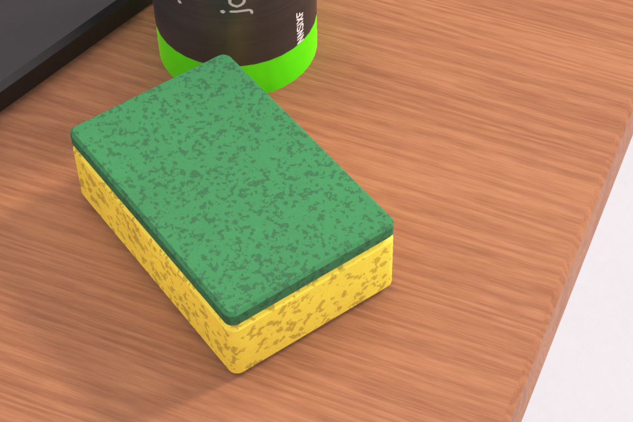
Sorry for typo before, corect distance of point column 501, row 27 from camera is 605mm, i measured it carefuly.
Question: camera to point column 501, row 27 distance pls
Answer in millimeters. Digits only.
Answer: 605

